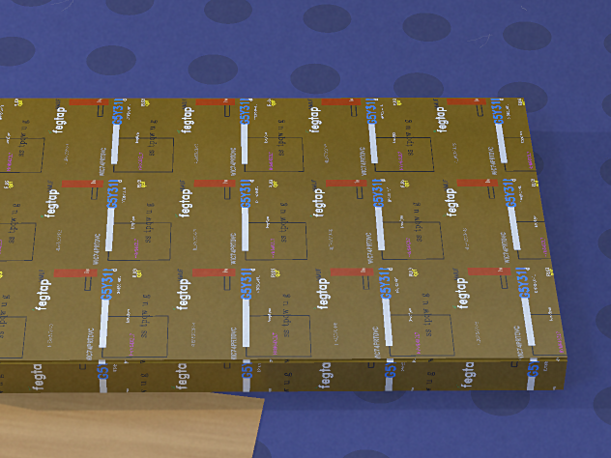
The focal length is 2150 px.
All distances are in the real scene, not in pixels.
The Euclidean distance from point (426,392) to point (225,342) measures 8.1 cm.
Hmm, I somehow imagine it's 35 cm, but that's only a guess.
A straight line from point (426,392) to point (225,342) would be 8.1 cm long.
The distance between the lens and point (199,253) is 87.1 cm.
